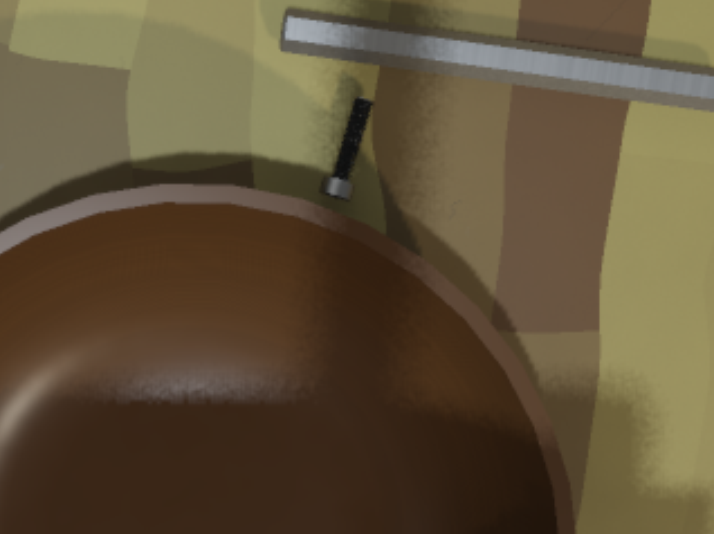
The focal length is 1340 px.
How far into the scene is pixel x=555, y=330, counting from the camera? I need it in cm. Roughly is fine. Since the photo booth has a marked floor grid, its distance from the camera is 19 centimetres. 19 centimetres.
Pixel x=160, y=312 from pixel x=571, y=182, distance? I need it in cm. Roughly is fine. Around 6 centimetres.
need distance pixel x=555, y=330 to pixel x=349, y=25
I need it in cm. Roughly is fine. Around 5 centimetres.
